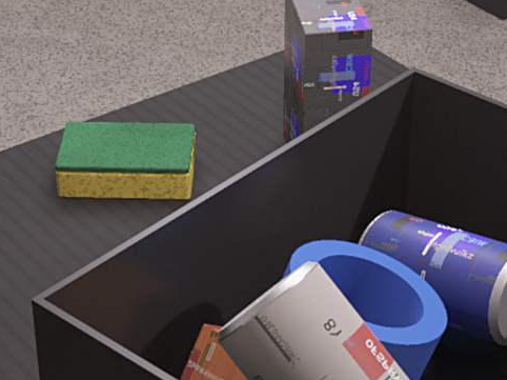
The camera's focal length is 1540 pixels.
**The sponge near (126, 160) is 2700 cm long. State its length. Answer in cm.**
That 2700 cm doesn't fit this picture. I'd estimate 11.6 cm.

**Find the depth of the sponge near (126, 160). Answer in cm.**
approx. 130.1 cm

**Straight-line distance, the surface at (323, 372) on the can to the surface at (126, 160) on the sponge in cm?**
approx. 48.6 cm

